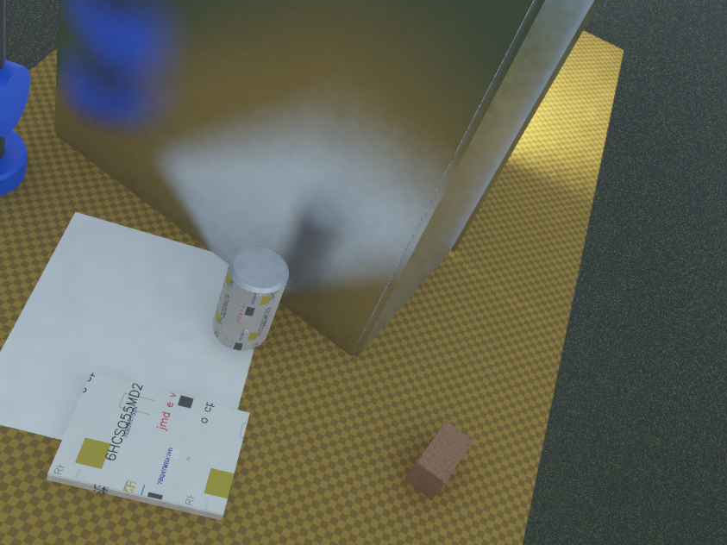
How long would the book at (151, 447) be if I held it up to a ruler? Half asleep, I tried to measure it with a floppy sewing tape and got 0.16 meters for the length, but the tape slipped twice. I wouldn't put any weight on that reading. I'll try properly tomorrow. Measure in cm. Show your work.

Depth ≈ 85.8 cm
Edges: (68, 425), (235, 468)
Apparent size = √((235 − 68)² + (468 − 425)²) = 172 px
Focal length ≈ 830 px
Actual size = depth × apparent size ÷ focal length = 85.8 × 172 ÷ 830 = 17.8 cm
